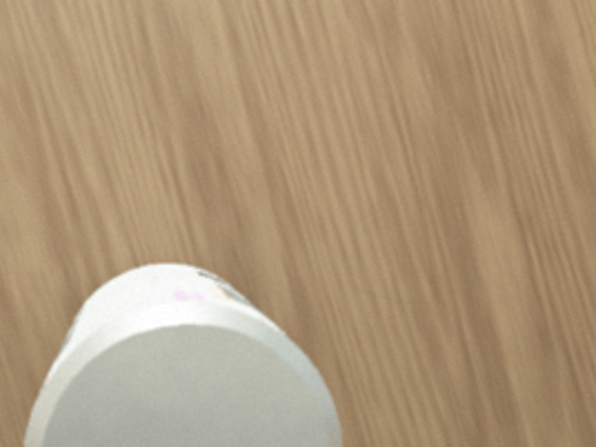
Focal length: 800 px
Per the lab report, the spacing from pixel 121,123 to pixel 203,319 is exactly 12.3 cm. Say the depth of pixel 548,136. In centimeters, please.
31.3
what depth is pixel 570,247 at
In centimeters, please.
31.6
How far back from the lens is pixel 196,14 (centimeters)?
28.4
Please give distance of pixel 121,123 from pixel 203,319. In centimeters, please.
12.3
